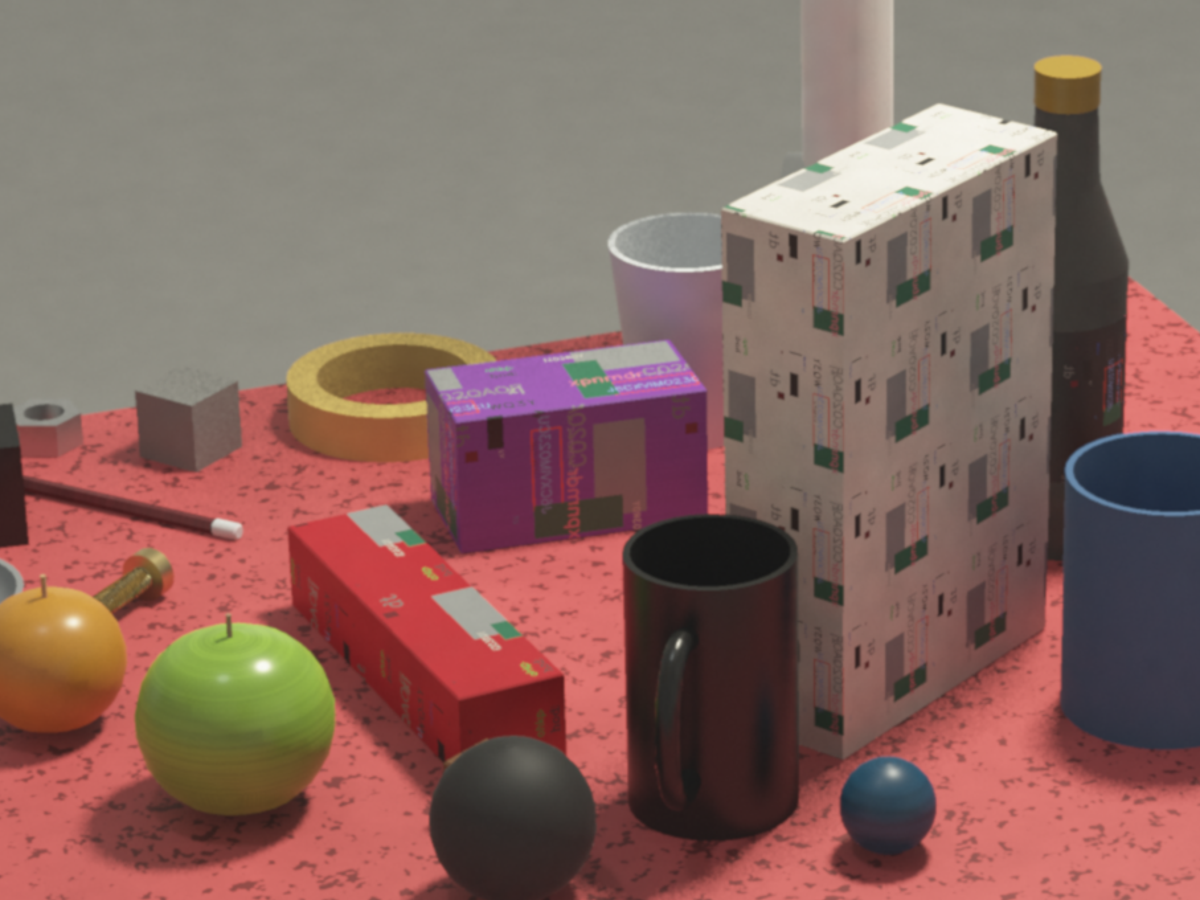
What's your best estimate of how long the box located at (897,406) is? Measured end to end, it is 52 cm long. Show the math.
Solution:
Real span = 52.0 cm (your figure)
There's nothing to calculate: the length is 52.0 cm.
